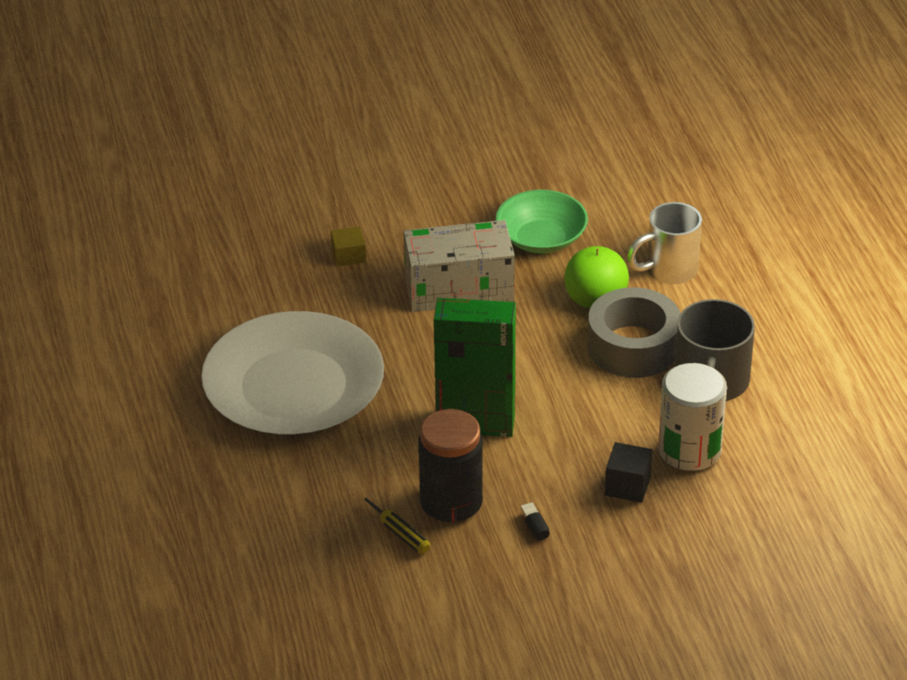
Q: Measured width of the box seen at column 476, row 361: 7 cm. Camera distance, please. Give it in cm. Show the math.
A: Actual size ≈ 7.0 cm (given)
Edge pixels: (434, 367), (515, 367)
Apparent size = 515 - 434 = 81 px
Focal length ≈ 2530 px
Distance = focal length · actual size / apparent size = 2530 · 7.0 / 81 = 218.6 cm
